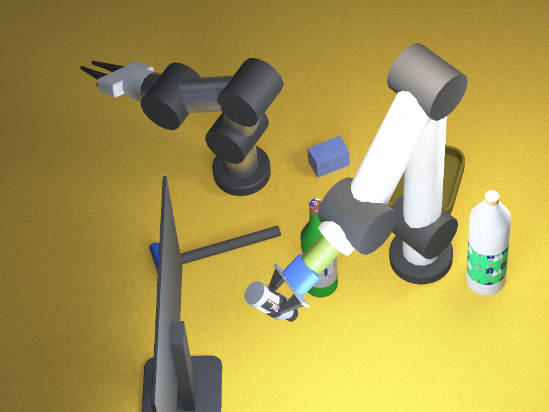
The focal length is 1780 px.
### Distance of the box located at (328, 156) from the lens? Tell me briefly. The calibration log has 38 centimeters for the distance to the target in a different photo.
Somewhere near 412 centimeters.

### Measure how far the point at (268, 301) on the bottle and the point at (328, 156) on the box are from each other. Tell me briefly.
Approximately 66 centimeters.

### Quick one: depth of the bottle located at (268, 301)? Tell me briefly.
I'd estimate 355 centimeters.

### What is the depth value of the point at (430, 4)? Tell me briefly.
446 centimeters from the camera.

